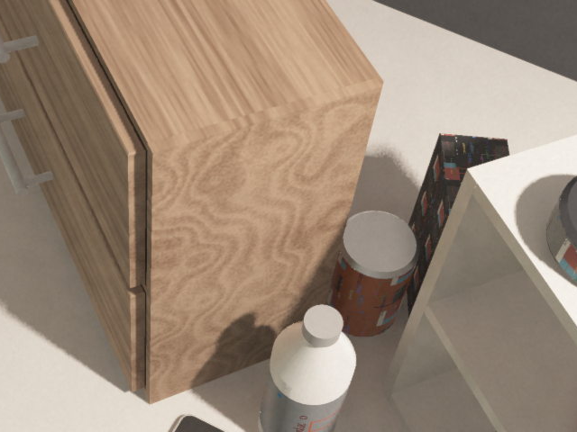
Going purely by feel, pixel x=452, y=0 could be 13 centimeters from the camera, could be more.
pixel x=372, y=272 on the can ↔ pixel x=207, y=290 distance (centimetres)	16
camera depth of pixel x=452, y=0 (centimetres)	123
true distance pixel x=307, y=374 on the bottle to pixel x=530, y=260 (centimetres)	22
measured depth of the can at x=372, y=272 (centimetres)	90
